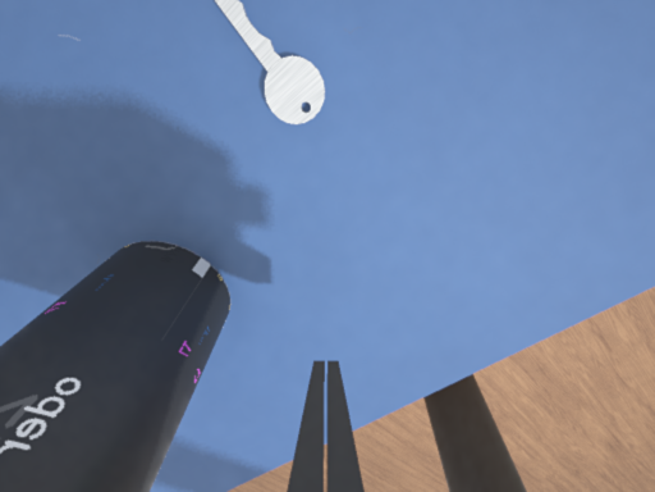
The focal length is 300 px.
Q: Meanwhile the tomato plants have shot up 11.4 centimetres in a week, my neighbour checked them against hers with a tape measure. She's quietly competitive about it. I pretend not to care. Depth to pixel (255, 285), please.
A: Depth: 16.3 centimetres.
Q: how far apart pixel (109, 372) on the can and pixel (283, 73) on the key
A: Straight line: 11.4 centimetres.
